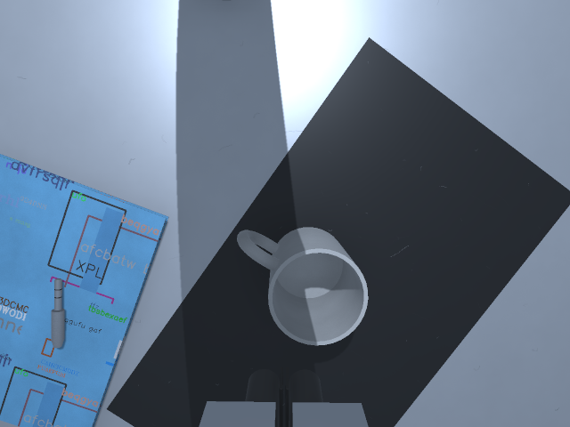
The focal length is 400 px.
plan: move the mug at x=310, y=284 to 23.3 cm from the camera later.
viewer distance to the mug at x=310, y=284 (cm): 38.9
